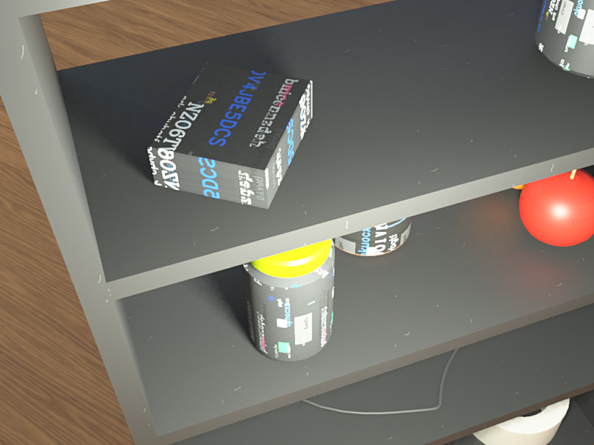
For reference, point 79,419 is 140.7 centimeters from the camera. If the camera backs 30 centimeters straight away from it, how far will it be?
170.7 centimeters

